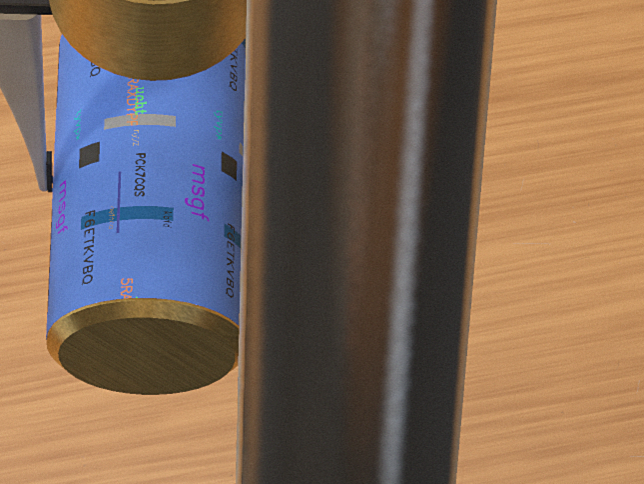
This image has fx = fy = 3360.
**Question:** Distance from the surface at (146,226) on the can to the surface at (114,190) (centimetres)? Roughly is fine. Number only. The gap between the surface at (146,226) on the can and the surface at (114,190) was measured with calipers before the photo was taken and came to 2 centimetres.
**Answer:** 2

